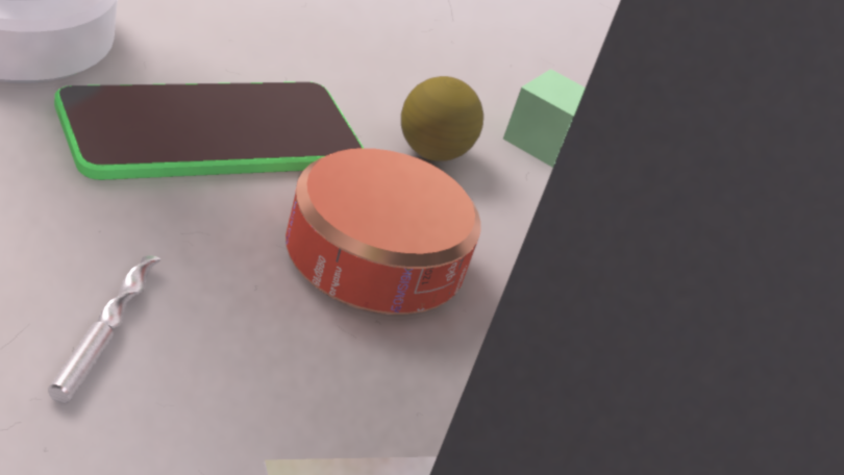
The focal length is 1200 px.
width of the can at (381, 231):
8.1 cm
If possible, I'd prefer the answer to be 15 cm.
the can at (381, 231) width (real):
8.1 cm
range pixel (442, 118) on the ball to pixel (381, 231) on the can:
11.2 cm
